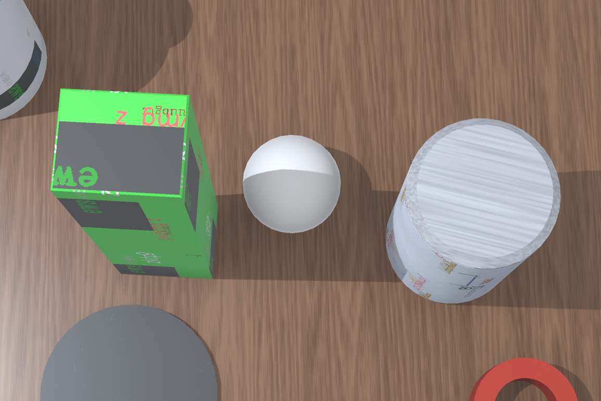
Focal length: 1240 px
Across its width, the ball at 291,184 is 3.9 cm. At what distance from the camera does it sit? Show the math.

Real size ≈ 3.9 cm (given)
Edge pixels: (245, 168), (337, 199)
Size in pixels = √((337 − 245)² + (199 − 168)²) = 97 px
Depth = focal length × real size / size in pixels = 1240 × 3.9 / 97 = 49.9 cm
